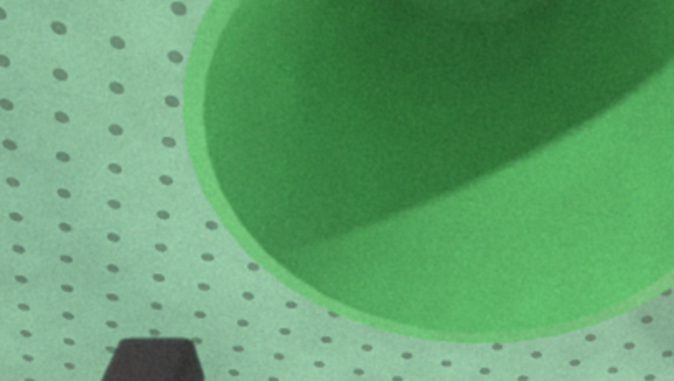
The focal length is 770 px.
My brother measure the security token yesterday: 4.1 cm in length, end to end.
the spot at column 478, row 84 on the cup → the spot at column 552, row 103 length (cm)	2.2
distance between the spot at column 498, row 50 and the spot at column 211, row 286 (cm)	15.1
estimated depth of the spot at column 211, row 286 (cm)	29.5
